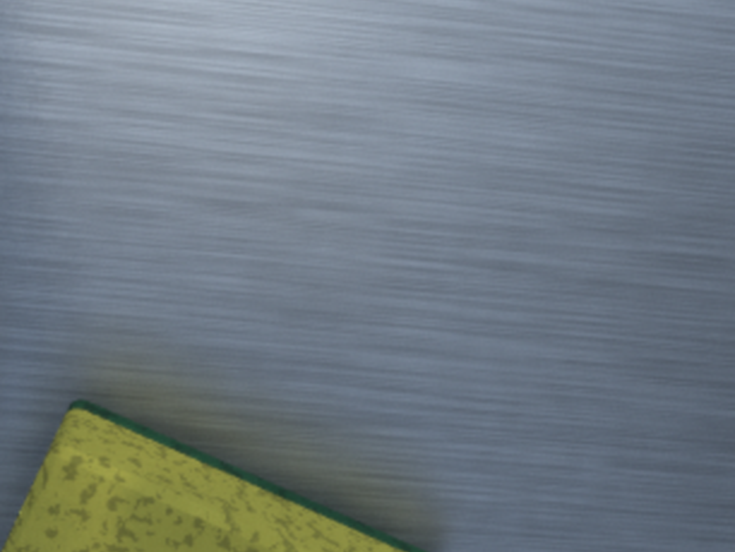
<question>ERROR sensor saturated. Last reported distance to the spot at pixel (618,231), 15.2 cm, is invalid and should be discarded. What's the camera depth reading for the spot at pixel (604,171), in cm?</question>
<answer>22.6</answer>
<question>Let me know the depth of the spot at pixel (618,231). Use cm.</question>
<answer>22.9</answer>
